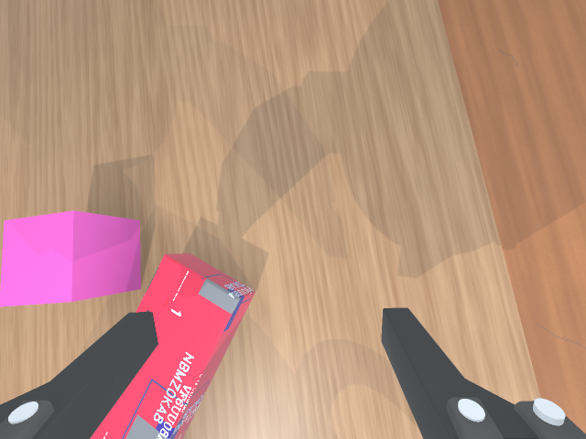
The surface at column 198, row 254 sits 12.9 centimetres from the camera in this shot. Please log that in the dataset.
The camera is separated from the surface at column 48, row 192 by 15.1 centimetres.
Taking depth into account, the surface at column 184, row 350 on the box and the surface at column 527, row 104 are 16.7 centimetres apart.
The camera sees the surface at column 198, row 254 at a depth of 12.9 centimetres.
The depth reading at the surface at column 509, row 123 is 10.9 centimetres.
